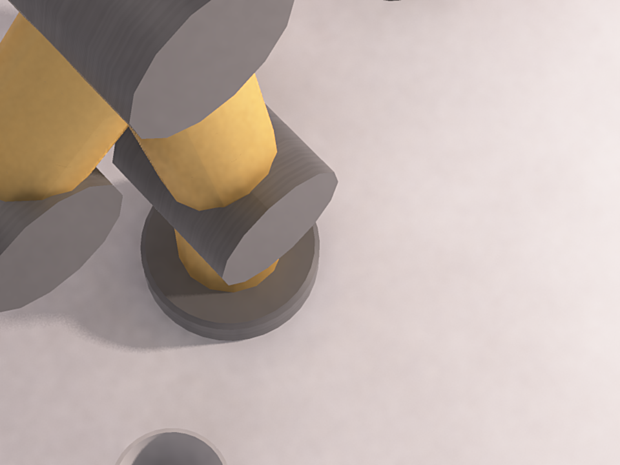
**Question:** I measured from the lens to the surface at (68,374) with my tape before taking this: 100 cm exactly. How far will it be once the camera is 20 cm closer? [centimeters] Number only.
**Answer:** 80

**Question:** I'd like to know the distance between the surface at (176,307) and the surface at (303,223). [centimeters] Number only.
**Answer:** 13.2

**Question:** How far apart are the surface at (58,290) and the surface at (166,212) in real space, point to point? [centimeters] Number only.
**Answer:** 18.1

